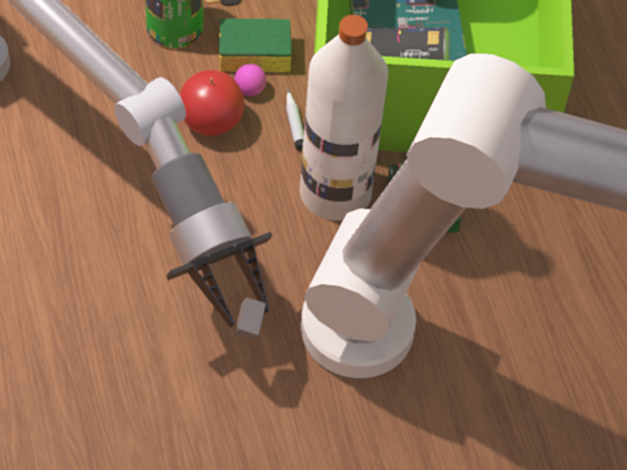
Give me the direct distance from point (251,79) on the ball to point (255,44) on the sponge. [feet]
around 0.2 feet
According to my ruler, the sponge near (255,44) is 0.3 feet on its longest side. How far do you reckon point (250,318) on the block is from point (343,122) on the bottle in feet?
around 0.8 feet
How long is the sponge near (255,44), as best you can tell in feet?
0.3 feet
